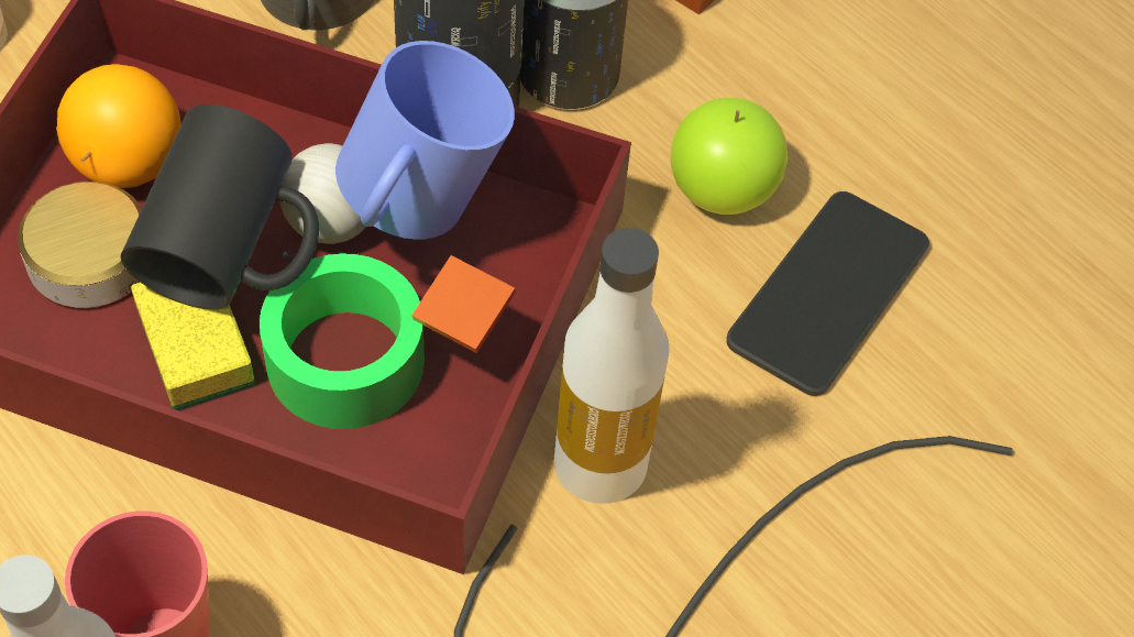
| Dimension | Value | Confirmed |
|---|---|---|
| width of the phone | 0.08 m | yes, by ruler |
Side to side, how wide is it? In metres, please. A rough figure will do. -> 0.08
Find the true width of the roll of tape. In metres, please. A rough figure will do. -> 0.11
